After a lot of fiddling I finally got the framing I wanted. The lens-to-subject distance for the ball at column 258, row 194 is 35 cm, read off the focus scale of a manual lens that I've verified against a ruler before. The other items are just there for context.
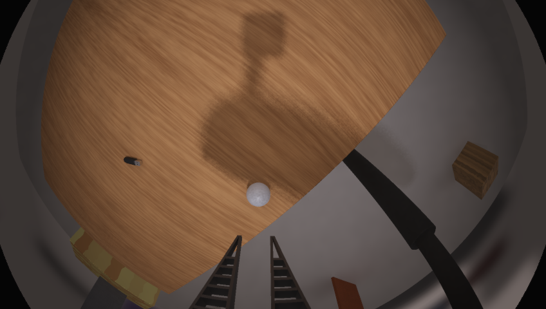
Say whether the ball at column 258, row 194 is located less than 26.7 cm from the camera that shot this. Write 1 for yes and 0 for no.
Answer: 0
